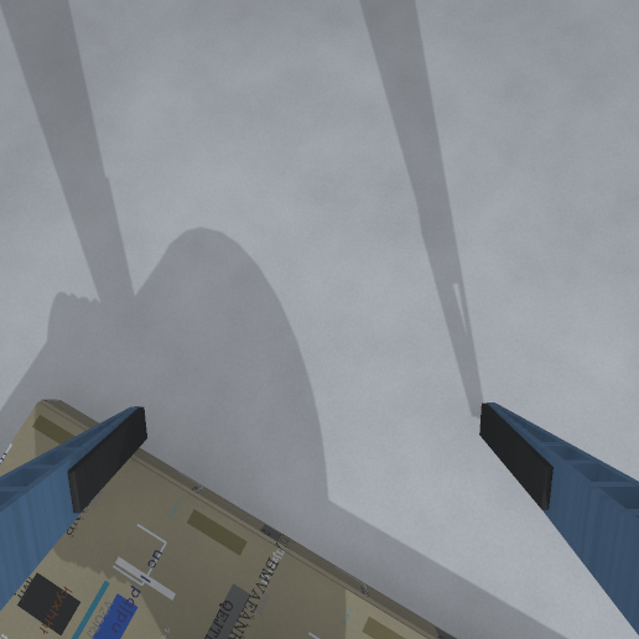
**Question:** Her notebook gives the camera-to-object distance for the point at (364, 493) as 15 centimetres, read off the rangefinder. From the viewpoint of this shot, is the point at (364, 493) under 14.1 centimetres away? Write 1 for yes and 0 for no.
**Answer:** 0

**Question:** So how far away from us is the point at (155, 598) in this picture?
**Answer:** Roughly 13.3 centimetres

